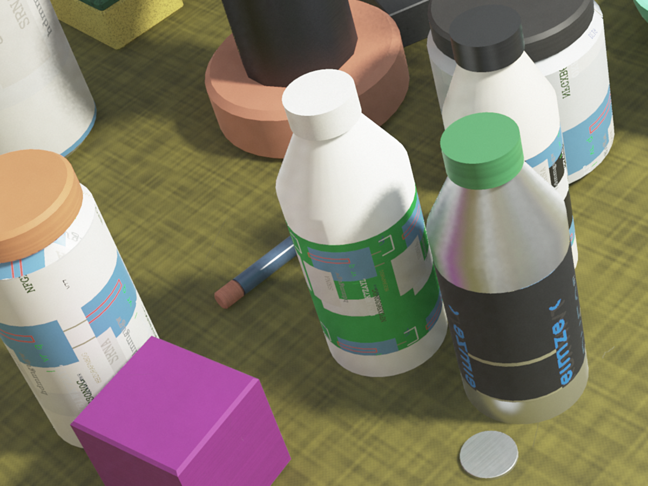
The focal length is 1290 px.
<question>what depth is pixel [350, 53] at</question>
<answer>721 millimetres</answer>
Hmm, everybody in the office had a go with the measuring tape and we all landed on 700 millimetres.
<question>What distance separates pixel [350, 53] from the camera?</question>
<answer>700 millimetres</answer>
